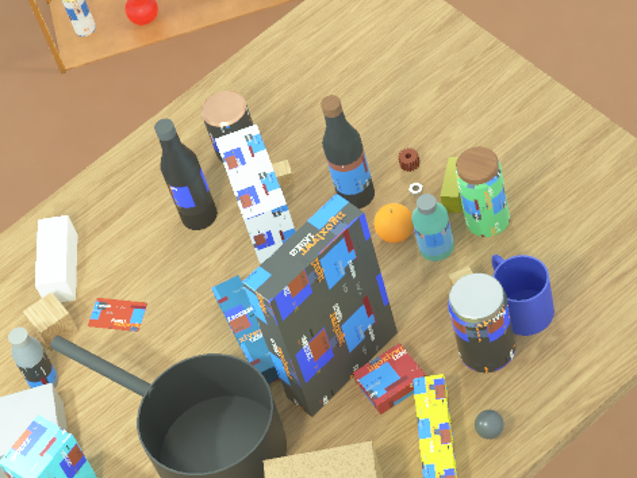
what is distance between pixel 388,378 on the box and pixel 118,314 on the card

1.5 ft

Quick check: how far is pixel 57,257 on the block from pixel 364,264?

1.9 ft

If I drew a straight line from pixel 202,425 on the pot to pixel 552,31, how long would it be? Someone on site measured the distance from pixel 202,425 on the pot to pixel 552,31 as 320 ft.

It looks closer to 6.2 ft, so I'd double-check that 320 ft.

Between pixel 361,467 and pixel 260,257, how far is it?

1.3 ft

